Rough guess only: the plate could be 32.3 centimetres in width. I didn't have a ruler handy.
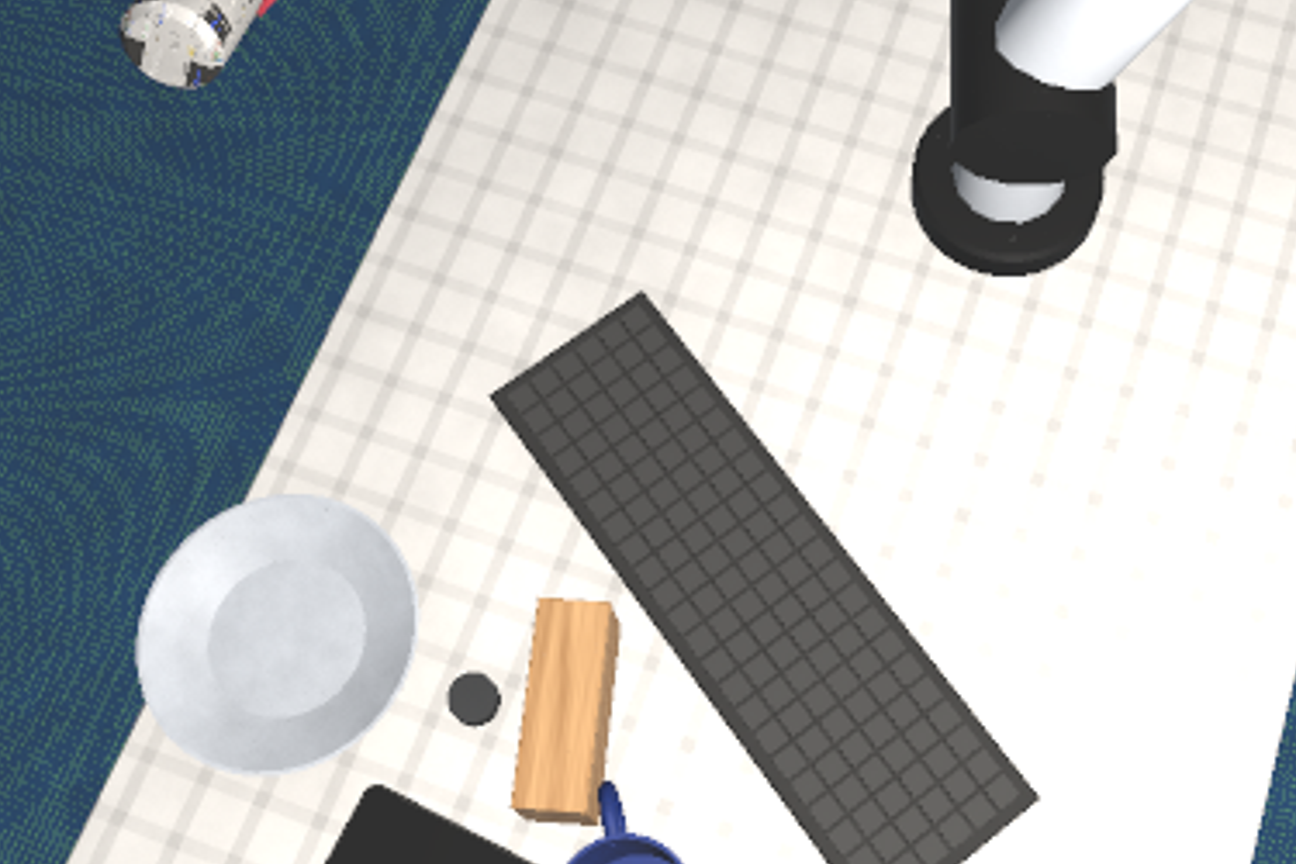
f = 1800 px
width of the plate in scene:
18.2 centimetres
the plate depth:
118.9 centimetres
